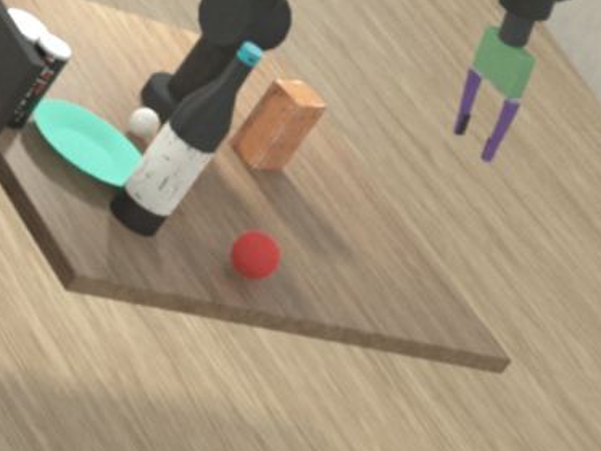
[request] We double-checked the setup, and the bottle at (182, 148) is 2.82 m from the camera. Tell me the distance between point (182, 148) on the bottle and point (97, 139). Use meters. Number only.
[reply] 0.2
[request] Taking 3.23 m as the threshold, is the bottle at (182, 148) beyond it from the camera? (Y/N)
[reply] N
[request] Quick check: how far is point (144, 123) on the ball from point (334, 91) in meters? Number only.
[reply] 2.23
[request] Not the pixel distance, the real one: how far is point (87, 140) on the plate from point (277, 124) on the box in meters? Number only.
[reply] 0.31
